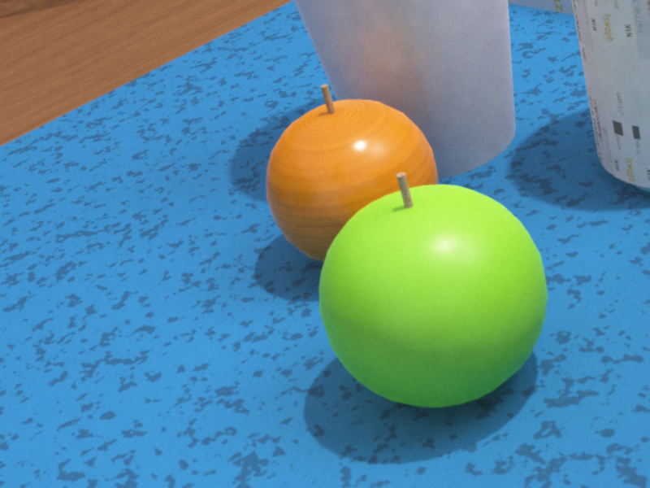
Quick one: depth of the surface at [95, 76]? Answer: 103.4 inches
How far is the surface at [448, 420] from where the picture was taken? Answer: 14.3 inches
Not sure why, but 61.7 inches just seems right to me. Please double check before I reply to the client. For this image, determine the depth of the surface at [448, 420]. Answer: 14.3 inches
